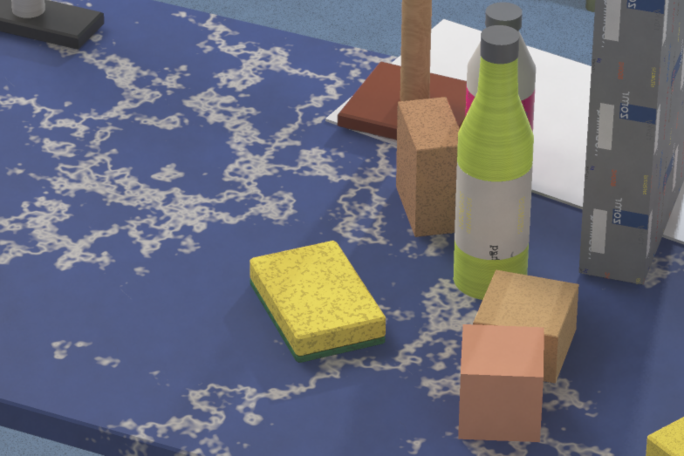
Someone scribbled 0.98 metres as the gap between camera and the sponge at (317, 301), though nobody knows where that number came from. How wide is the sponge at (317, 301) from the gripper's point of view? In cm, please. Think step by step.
Distance ≈ 223.2 cm
Endpoints: (275, 326), (358, 276)
Span in the image = √((358 - 275)² + (326 - 276)²) = 97 px
Focal length ≈ 2830 px
Actual span = distance · span in the image / focal length = 223.2 · 97 / 2830 = 7.7 cm
